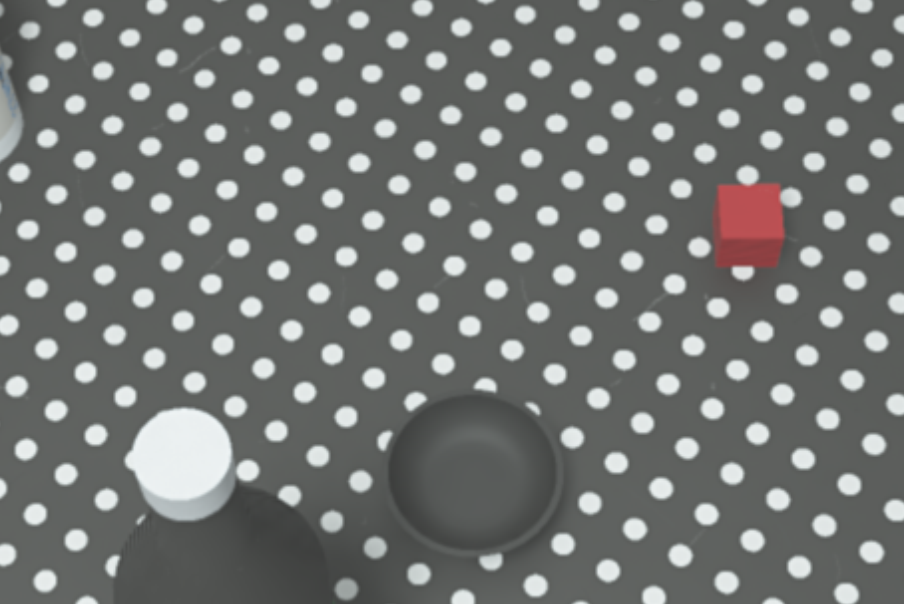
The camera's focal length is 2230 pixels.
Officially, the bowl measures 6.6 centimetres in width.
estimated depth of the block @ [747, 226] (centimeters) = 84.1
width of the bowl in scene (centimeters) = 6.6
